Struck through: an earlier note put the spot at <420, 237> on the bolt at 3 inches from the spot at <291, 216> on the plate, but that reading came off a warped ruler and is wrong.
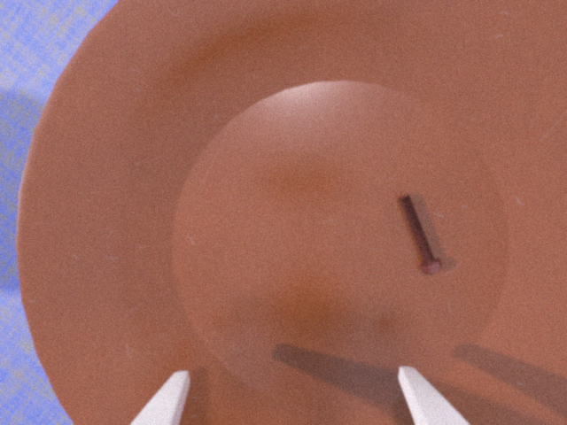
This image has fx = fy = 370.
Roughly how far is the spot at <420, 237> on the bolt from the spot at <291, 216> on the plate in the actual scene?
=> 2 inches
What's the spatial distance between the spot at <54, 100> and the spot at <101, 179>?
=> 1 inch
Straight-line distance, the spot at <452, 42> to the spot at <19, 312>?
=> 7 inches
